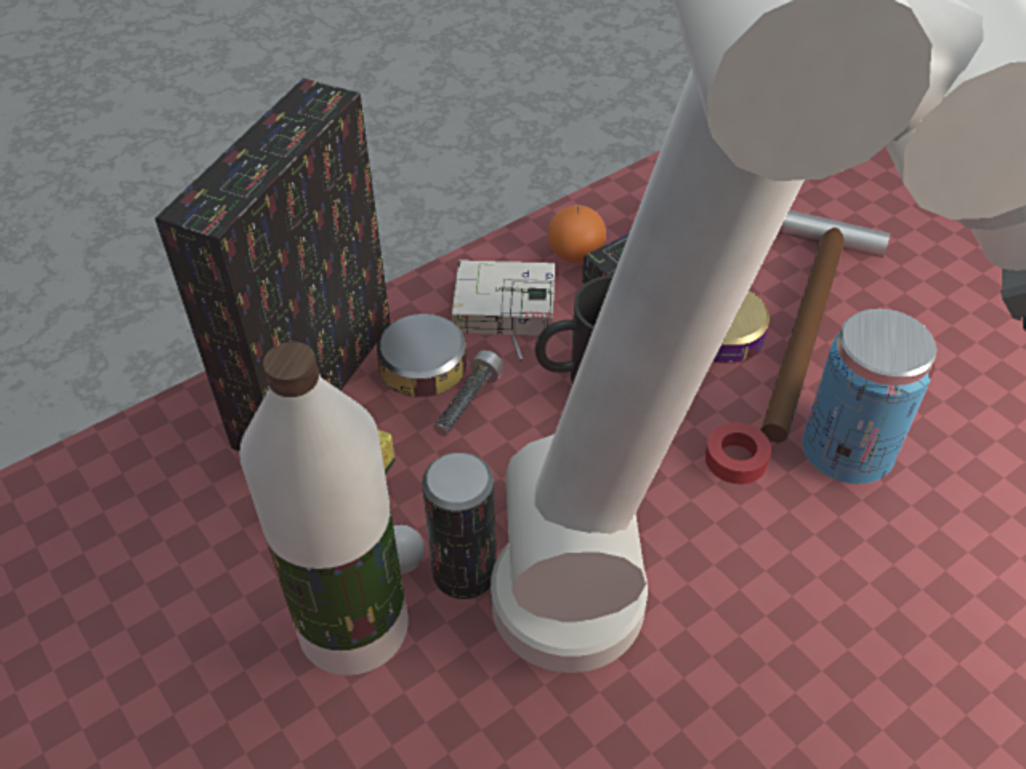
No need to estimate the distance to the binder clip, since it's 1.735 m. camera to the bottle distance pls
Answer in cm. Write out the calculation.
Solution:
Actual size ≈ 8.4 cm
Endpoints: (261, 527), (387, 487)
Size in pixels = √((387 - 261)² + (527 - 487)²) = 132 px
Focal length ≈ 1050 px
Depth = focal length · actual size / size in pixels = 1050 · 8.4 / 132 = 66.8 cm
